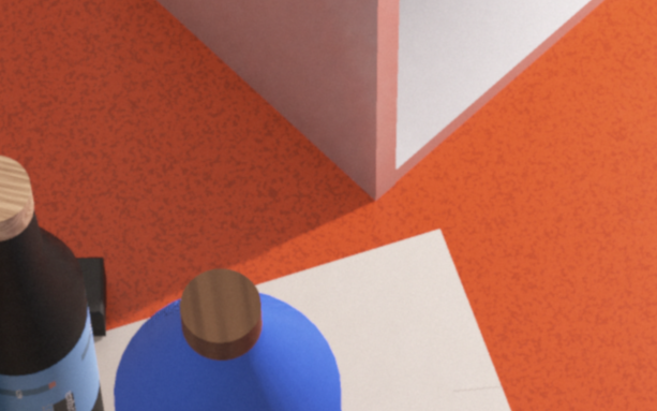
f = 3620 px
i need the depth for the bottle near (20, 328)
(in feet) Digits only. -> 4.9
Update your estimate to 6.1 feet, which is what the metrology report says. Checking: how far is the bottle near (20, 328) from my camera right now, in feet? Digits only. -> 6.1
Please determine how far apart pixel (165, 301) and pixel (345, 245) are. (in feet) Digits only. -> 0.4
